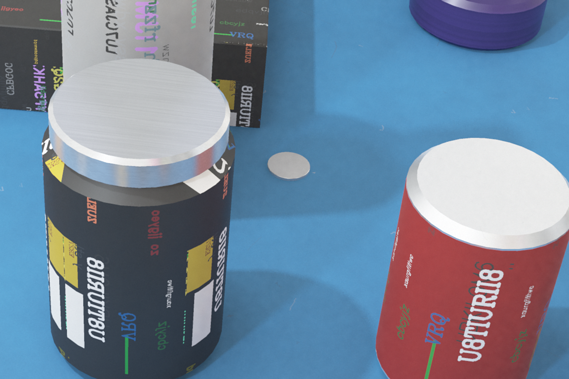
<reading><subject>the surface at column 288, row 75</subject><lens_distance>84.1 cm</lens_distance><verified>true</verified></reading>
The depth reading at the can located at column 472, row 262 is 55.3 cm.
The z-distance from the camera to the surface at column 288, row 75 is 84.1 cm.
